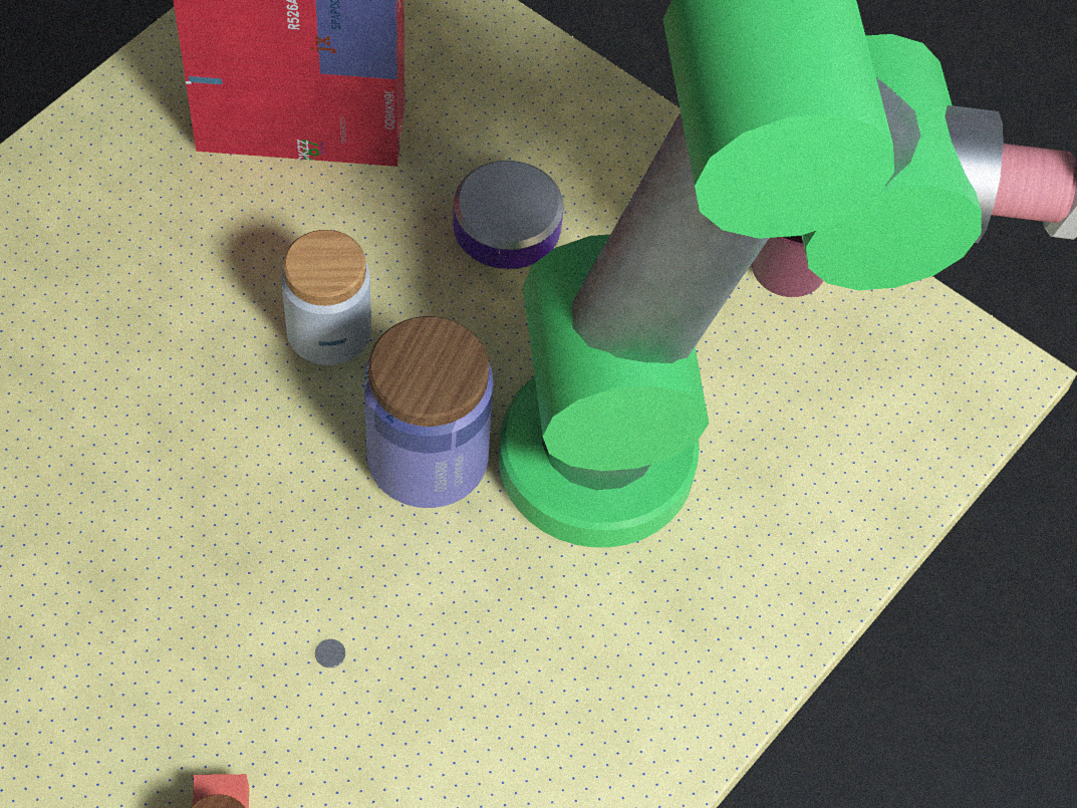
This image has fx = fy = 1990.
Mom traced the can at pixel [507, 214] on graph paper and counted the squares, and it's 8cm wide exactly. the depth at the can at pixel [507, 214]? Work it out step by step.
True span = 8.0 cm (as stated)
Opposite edges: (453, 214), (562, 214)
Span in the image = 562 - 453 = 109 px
Depth = focal length * true span / span in the image = 1990 * 8.0 / 109 = 146.1 cm
